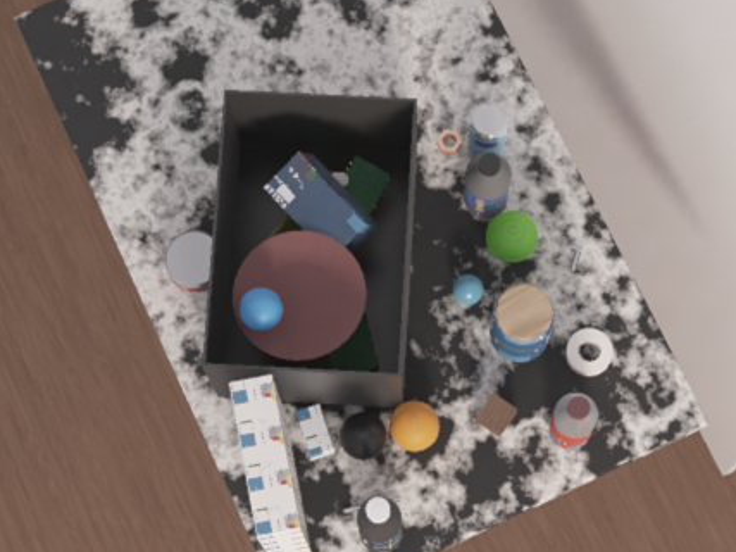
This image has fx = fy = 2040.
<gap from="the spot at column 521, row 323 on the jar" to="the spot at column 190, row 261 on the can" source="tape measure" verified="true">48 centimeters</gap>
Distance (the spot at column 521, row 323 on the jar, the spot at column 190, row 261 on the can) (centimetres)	48
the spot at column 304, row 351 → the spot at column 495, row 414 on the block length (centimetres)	29
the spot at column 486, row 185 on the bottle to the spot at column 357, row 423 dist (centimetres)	37
